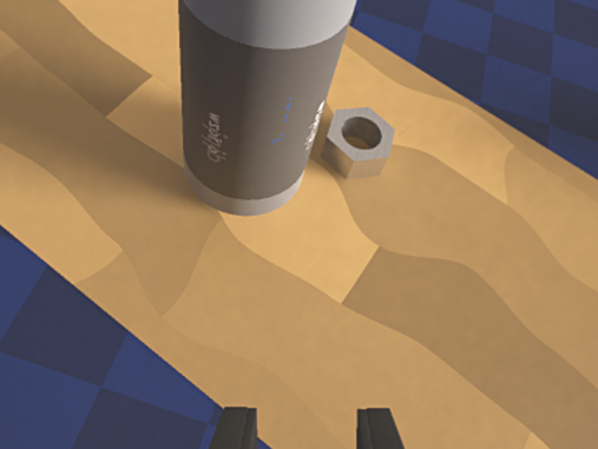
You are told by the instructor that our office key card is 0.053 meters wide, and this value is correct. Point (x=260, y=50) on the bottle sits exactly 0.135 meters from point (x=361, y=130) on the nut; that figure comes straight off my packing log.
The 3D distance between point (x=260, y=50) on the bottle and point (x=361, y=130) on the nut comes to 0.135 meters.
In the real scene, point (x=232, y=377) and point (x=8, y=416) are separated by 0.087 meters, point to point.
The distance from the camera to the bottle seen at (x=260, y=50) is 0.173 meters.
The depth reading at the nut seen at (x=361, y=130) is 0.299 meters.
